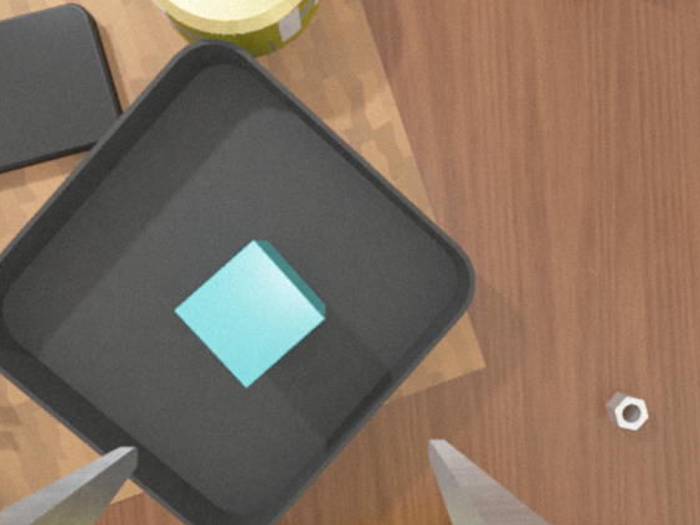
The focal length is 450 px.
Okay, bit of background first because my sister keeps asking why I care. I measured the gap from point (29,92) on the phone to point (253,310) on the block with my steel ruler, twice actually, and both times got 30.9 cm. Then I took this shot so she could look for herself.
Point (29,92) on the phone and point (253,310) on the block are 30.9 cm apart.
